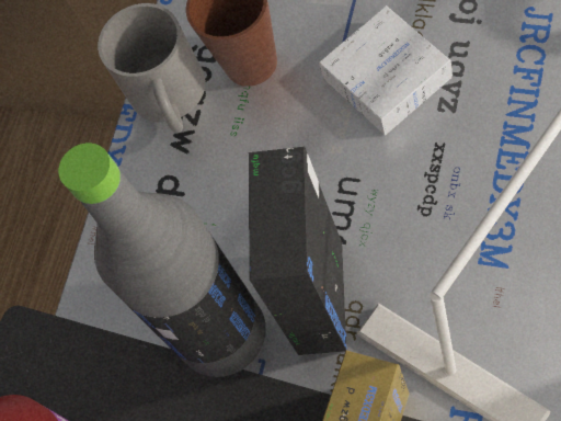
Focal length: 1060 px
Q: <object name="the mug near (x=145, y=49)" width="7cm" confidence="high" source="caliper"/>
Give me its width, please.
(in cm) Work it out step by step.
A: True span ≈ 7.0 cm, as given
No estimate is needed, so the answer is 7.0 cm.
